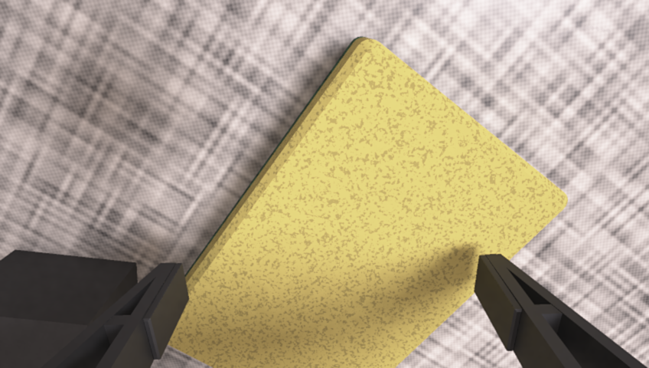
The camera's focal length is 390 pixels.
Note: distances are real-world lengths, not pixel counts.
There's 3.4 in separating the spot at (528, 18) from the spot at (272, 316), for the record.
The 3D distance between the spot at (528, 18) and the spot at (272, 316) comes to 3.4 in.
